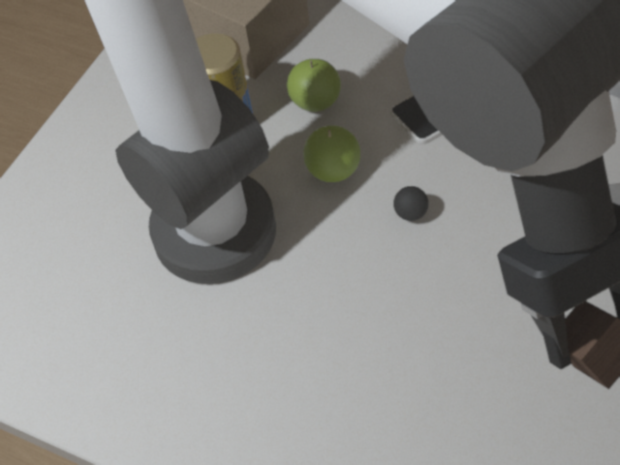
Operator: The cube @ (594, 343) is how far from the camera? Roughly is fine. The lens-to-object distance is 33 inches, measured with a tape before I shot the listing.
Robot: The stated value is 33 inches.
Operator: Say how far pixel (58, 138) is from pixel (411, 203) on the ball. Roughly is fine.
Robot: I get 21 inches.
